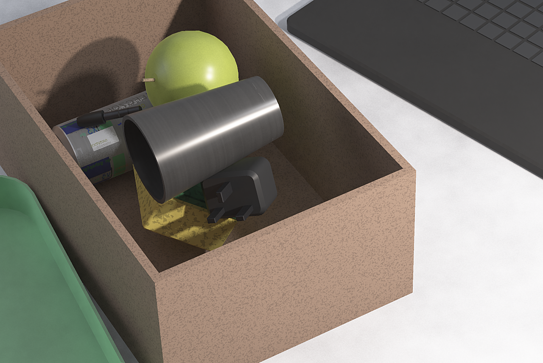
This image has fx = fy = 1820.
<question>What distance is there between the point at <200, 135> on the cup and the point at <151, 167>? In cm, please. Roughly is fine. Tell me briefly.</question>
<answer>Estimated: 6 centimeters.</answer>
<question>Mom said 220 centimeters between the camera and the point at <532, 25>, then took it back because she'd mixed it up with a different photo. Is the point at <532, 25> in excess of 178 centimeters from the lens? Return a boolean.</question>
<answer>False</answer>
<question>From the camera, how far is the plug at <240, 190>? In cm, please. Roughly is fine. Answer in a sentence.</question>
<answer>The plug at <240, 190> sits about 128 centimeters away.</answer>
